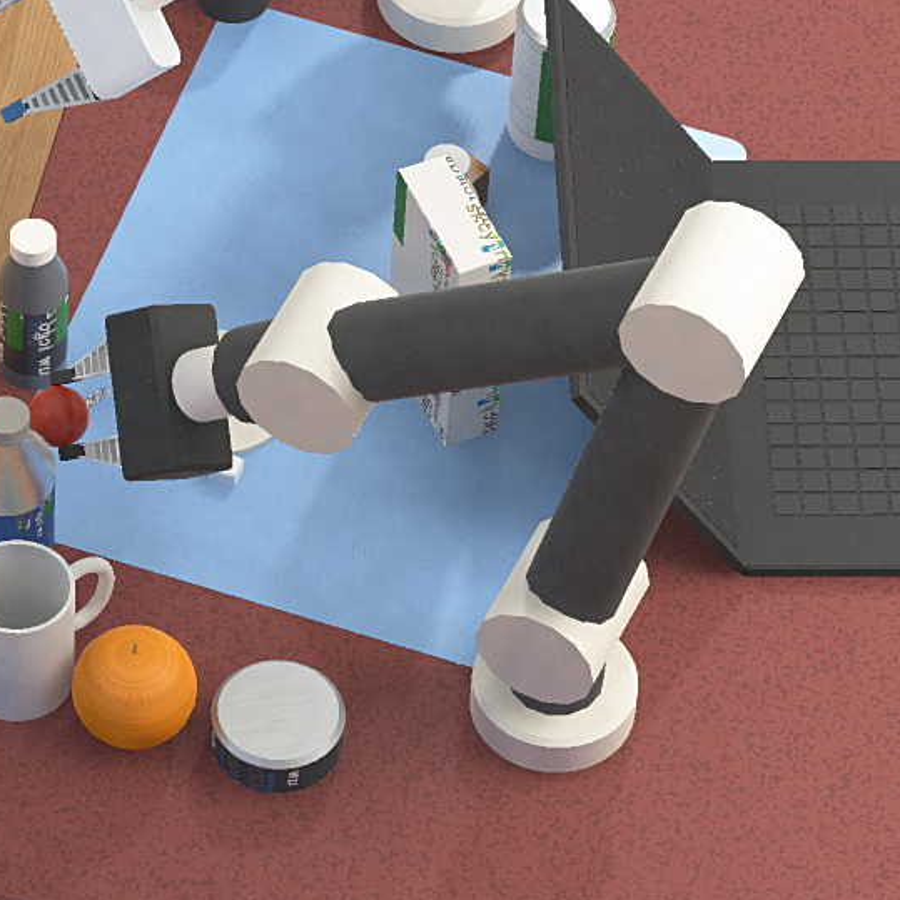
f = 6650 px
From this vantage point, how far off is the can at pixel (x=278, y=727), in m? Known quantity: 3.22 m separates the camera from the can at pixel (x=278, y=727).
3.22 m
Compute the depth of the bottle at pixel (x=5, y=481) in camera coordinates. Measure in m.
3.22 m
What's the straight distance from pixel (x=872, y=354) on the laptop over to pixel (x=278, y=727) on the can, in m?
0.4 m
